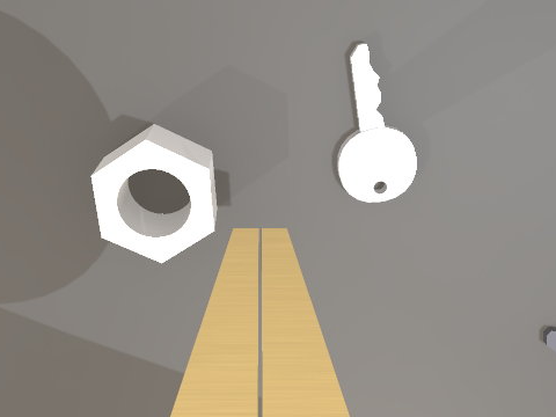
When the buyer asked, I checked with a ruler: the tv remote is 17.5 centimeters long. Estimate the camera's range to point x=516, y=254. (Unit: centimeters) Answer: 20.1
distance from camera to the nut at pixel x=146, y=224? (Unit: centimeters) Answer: 18.1
